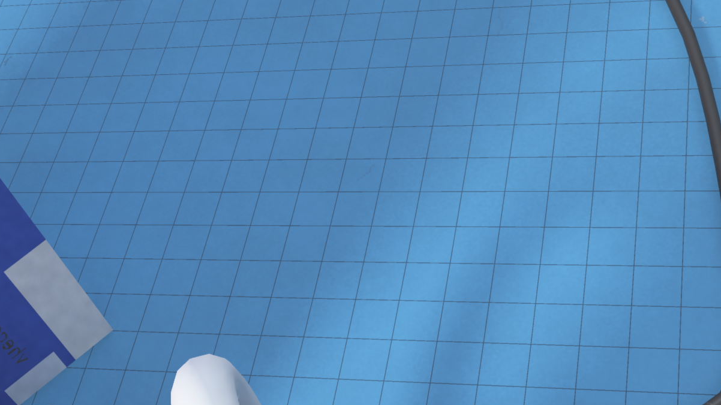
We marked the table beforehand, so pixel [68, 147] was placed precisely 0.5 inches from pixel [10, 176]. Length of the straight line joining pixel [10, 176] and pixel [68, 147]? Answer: 0.5 inches
